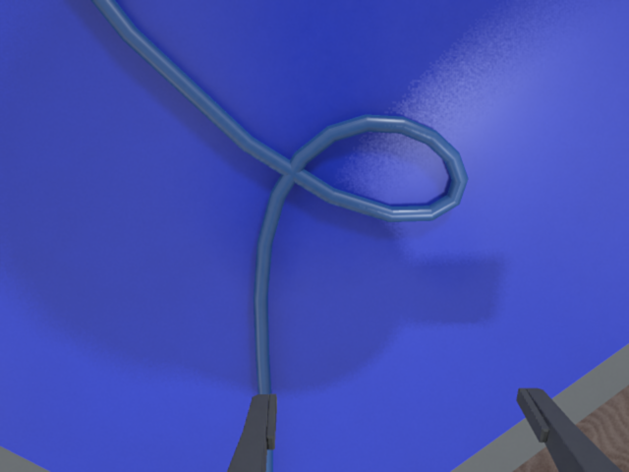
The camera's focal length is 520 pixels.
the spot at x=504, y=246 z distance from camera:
0.15 m
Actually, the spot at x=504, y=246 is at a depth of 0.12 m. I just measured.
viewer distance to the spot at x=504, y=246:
0.12 m
